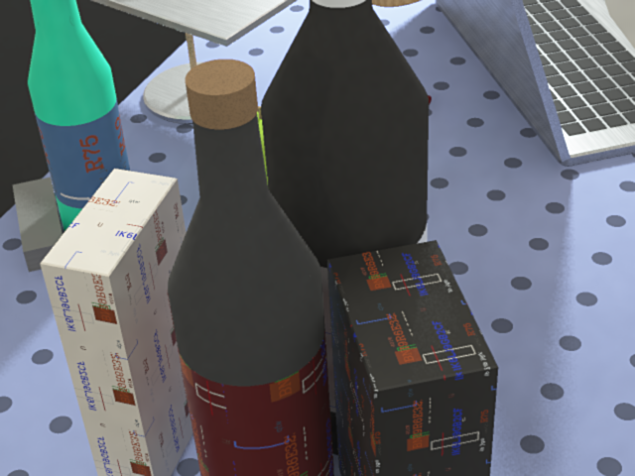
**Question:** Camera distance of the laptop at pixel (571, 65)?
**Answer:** 101.8 centimetres

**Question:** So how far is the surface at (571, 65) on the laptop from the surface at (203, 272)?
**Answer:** 60.7 centimetres

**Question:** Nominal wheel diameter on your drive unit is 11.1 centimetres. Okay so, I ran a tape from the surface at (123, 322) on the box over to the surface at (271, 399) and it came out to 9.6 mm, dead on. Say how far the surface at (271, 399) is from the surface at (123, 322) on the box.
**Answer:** It looks closer to 9.6 centimetres, so I'd double-check that 9.6 mm.

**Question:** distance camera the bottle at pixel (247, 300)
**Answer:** 51.1 centimetres

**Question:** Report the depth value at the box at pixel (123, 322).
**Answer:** 58.5 centimetres

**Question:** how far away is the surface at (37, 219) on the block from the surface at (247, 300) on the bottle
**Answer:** 40.2 centimetres

